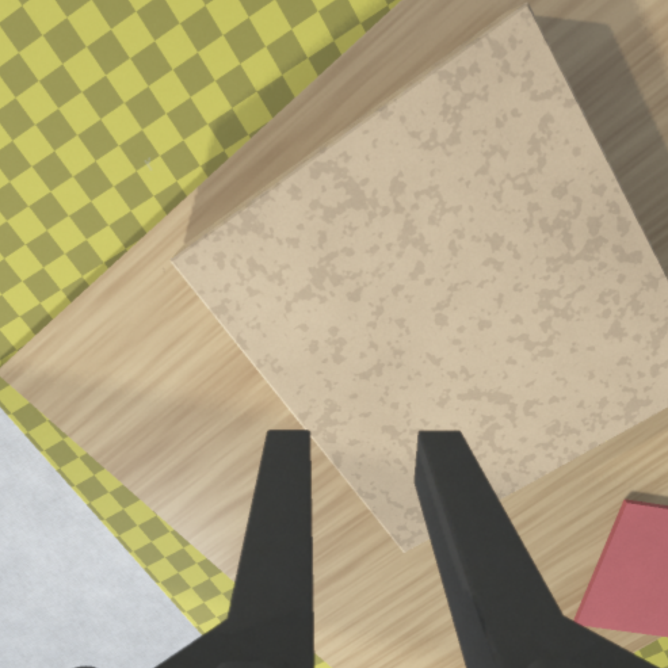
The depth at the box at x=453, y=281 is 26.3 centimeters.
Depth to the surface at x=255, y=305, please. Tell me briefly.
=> 26.4 centimeters from the camera.
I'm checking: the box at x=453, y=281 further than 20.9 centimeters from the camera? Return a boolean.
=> true
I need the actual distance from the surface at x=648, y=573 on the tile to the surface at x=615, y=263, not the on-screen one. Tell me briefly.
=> Straight line: 19.8 centimeters.
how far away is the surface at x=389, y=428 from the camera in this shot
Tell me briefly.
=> 28.7 centimeters from the camera.
